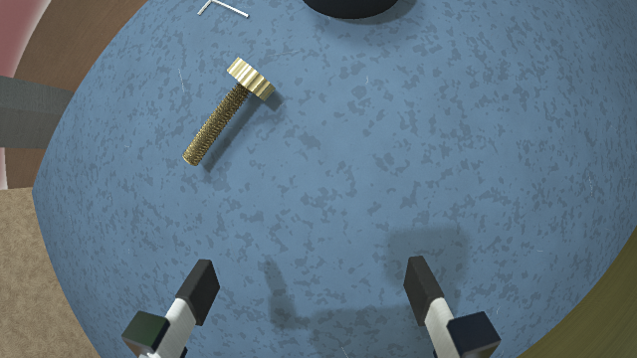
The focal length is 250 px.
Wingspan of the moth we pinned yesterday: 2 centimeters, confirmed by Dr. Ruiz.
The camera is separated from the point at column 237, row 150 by 19 centimeters.
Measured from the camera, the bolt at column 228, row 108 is 17 centimeters away.
